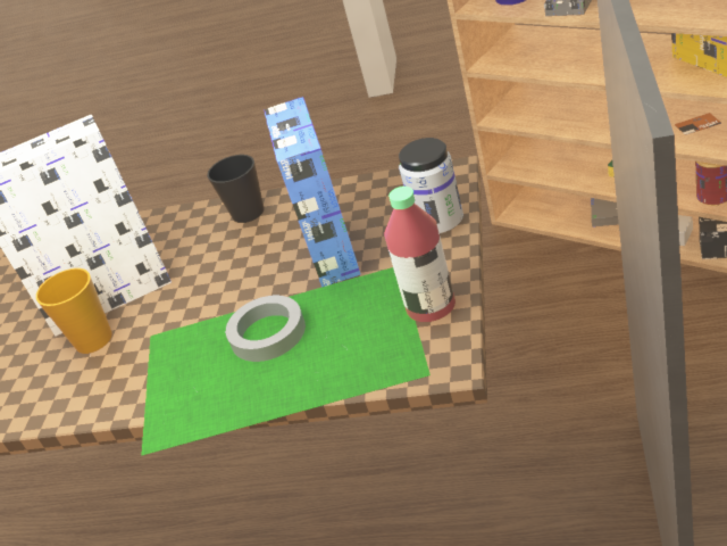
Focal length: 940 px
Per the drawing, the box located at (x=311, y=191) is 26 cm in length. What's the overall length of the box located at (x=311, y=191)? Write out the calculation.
True size = 26.0 cm (given)
There's nothing to calculate: the length is 26.0 cm.
